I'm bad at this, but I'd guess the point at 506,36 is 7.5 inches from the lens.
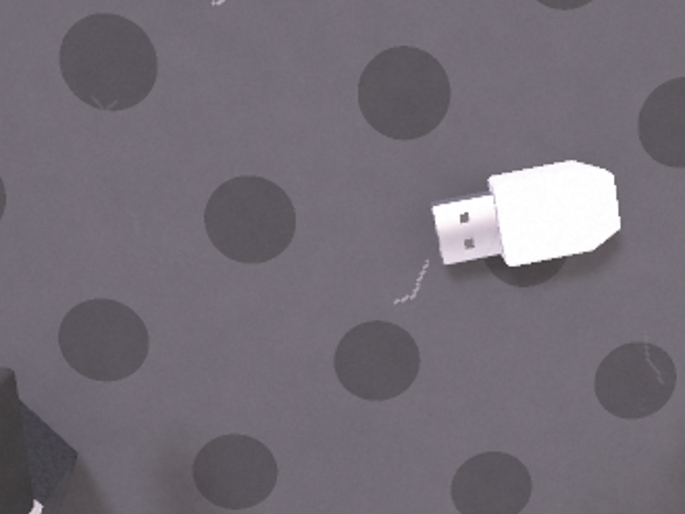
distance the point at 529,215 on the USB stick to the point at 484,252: 0.5 inches
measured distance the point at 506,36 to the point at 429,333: 2.4 inches
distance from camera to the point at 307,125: 6.5 inches
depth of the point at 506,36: 6.3 inches
